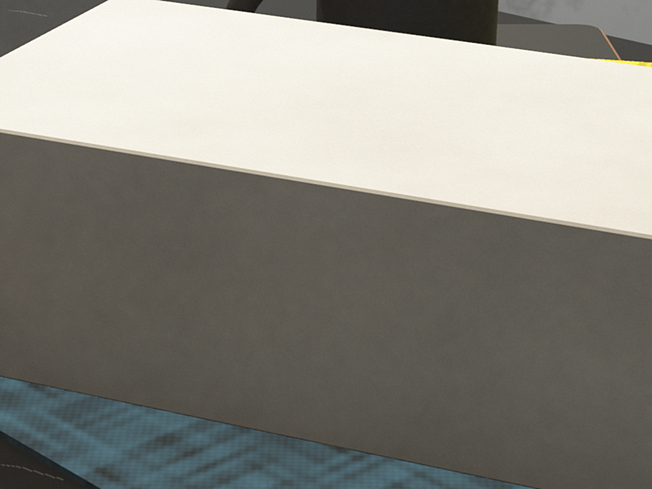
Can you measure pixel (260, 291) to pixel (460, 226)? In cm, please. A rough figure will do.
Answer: 6cm.
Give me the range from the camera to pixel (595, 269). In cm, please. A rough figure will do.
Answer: 53cm.
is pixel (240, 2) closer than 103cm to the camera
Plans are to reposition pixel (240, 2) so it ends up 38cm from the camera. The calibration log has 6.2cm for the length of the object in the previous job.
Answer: Yes.
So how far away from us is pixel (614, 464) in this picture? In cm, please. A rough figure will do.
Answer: 55cm.
